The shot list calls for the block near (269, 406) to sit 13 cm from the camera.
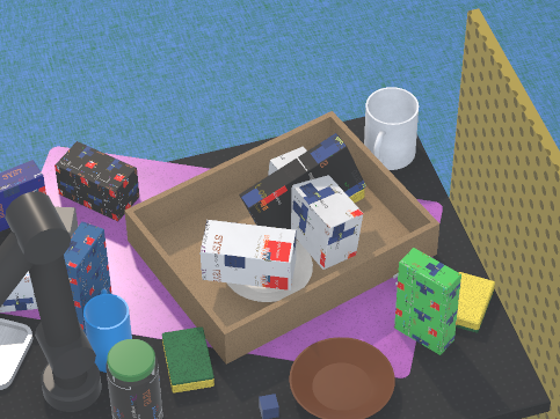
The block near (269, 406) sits 270 cm from the camera.
